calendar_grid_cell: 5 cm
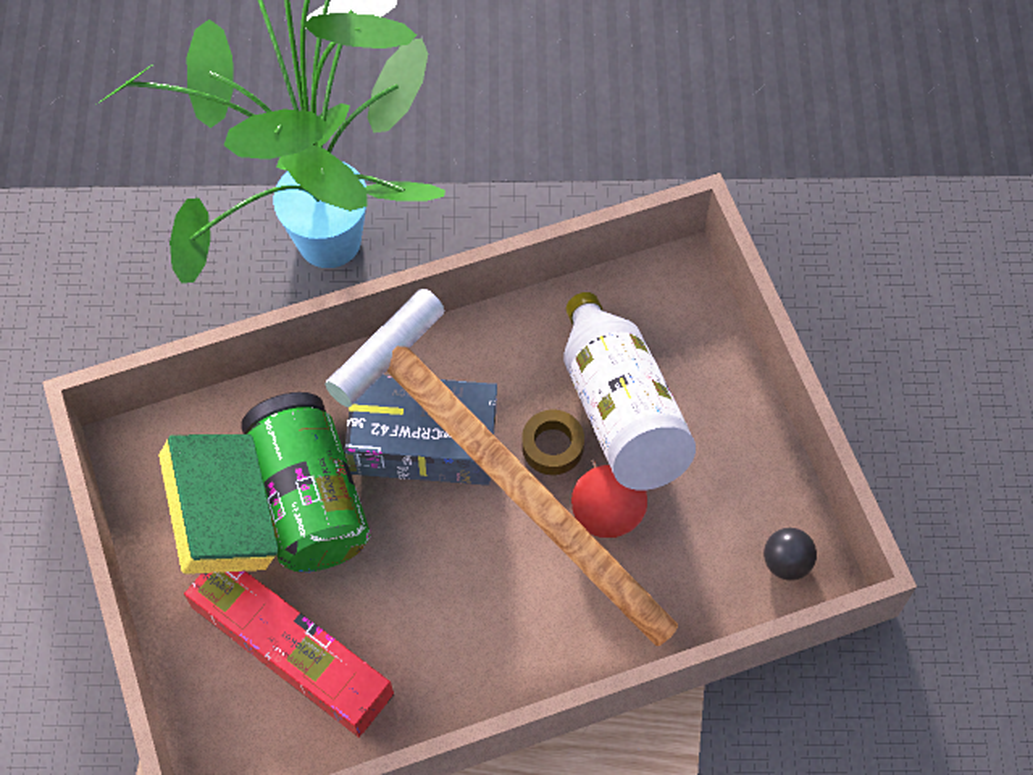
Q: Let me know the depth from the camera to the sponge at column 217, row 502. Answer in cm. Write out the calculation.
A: Actual span ≈ 11.3 cm
Edge pixels: (205, 435), (231, 571)
Apparent span = √((231 − 205)² + (571 − 435)²) = 138 px
Focal length ≈ 1700 px
Distance from the camera = focal length × actual span / apparent span = 1700 × 11.3 / 138 = 139.2 cm
